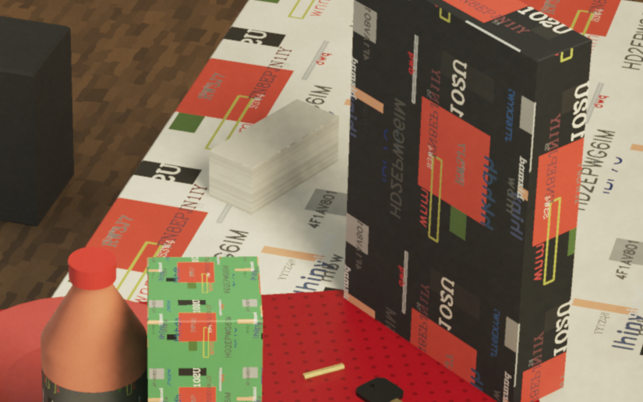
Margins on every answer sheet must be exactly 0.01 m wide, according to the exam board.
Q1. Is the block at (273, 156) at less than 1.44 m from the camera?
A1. no

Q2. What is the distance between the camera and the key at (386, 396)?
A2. 2 m

